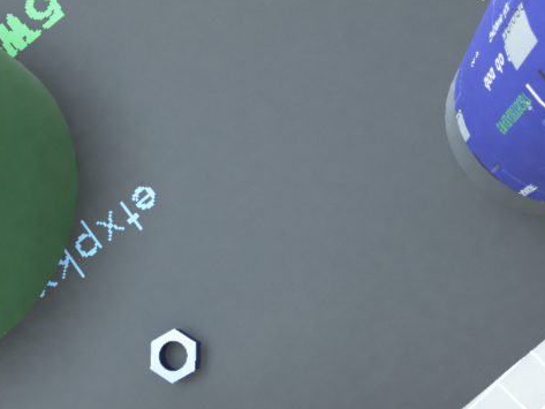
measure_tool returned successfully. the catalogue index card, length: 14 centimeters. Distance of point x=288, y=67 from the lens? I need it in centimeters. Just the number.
18
